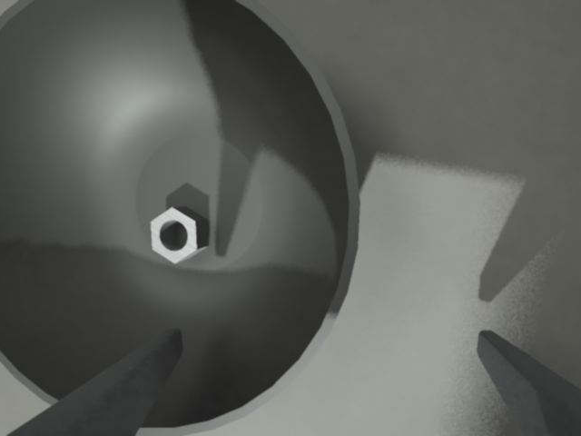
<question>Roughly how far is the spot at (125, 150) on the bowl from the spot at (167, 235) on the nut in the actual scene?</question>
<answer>4.1 centimetres</answer>
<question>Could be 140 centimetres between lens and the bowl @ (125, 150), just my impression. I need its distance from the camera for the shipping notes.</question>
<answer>17.2 centimetres</answer>
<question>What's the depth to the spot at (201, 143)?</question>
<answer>16.3 centimetres</answer>
